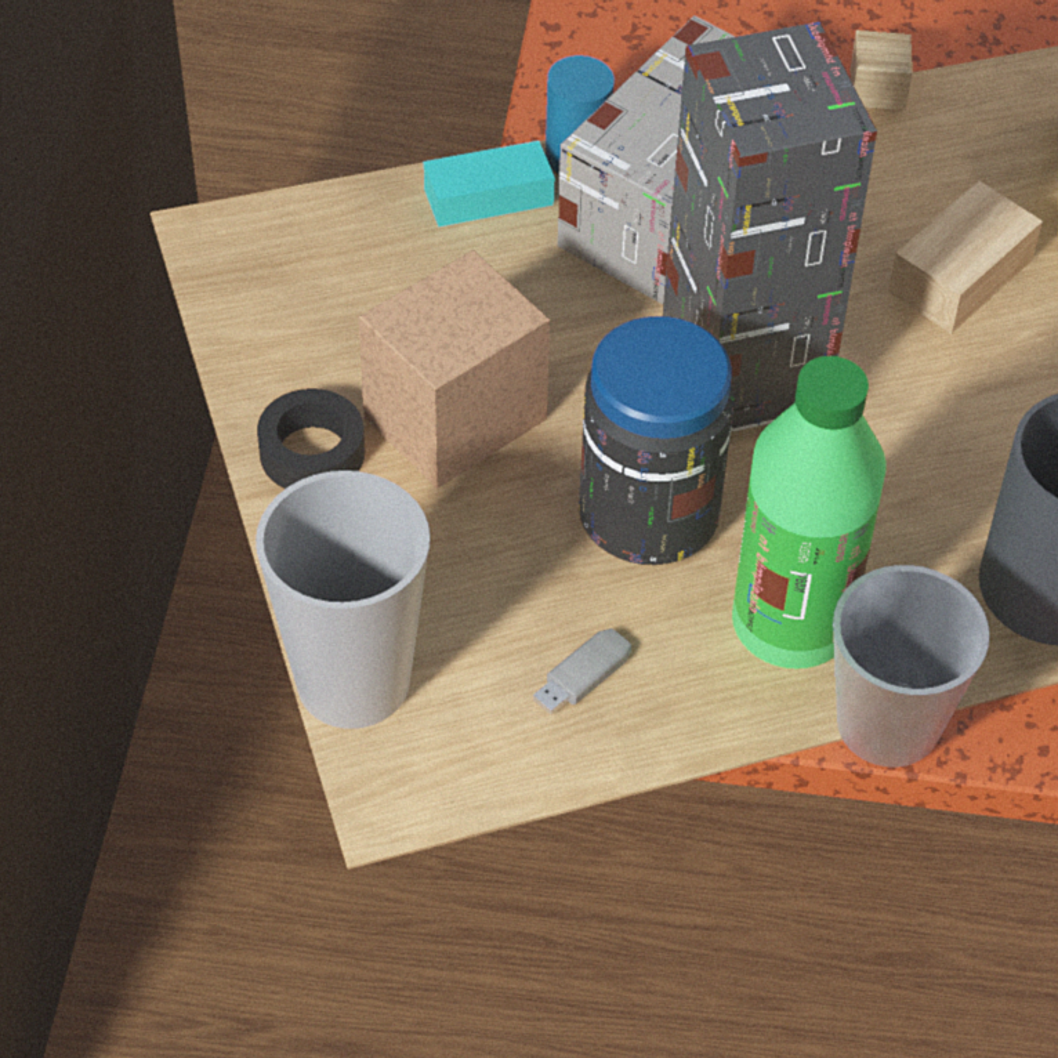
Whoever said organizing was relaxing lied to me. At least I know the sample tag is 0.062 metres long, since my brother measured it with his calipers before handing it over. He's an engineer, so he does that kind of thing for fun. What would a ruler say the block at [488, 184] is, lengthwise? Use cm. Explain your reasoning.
Distance from the camera ≈ 134.6 cm
Edge pixels: (427, 195), (551, 171)
Apparent span = √((551 - 427)² + (195 - 171)²) = 126 px
Focal length ≈ 2580 px
True span = distance from the camera × apparent span / focal length = 134.6 × 126 / 2580 = 6.6 cm
